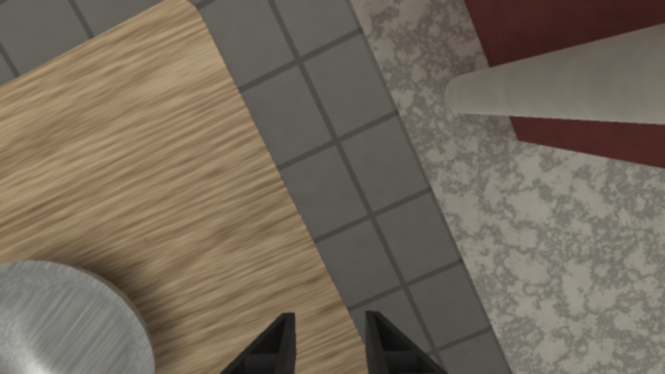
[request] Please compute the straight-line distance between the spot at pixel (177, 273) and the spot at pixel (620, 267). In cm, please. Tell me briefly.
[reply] About 122.1 cm apart.
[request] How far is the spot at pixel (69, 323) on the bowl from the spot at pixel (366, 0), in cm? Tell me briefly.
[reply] approx 93.8 cm
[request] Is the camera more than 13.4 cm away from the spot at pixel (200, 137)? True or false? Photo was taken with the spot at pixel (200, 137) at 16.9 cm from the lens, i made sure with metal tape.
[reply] true
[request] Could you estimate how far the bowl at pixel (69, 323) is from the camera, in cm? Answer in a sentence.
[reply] That's 18.1 cm.
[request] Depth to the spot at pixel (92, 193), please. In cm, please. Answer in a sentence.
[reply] It's 17.4 cm away.
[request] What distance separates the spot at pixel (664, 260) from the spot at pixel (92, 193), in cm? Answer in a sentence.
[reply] I get 132.5 cm.
